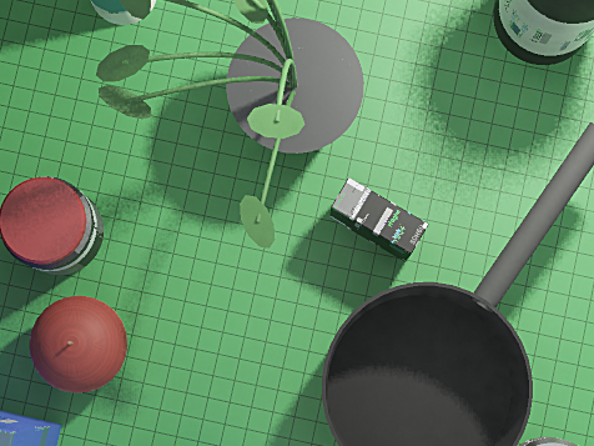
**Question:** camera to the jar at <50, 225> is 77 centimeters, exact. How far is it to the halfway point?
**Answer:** Going by the figure you gave, it's 38.5 centimeters.

